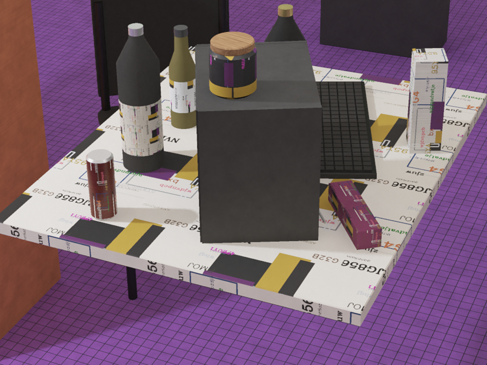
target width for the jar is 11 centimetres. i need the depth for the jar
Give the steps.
Actual span ≈ 8.2 cm
Edges: (209, 65), (256, 65)
Apparent span = 256 − 209 = 47 px
Focal length ≈ 1130 px
Distance = focal length × actual span / apparent span = 1130 × 8.2 / 47 = 197.1 cm
